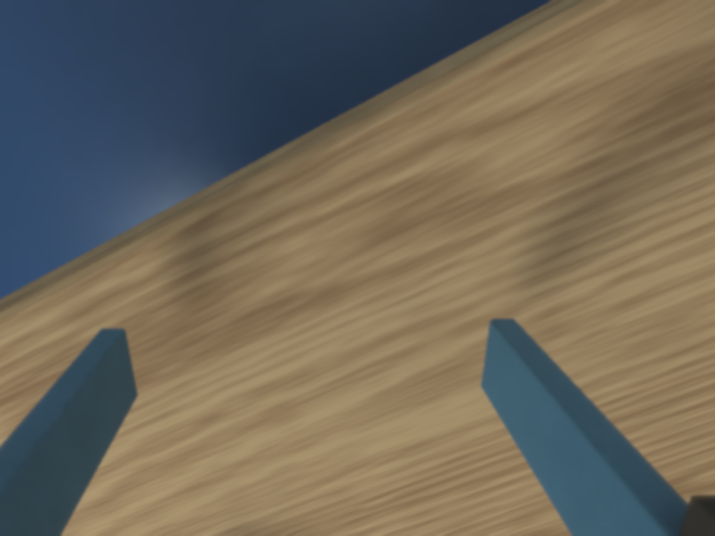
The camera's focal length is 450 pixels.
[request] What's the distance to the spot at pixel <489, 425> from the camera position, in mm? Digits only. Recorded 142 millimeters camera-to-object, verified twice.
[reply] 142
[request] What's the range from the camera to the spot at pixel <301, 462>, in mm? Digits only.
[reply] 141
